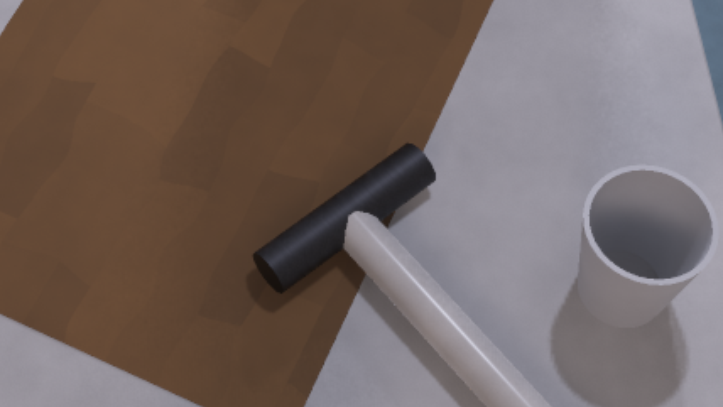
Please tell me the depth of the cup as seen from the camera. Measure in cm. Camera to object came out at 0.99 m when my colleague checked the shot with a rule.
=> 99
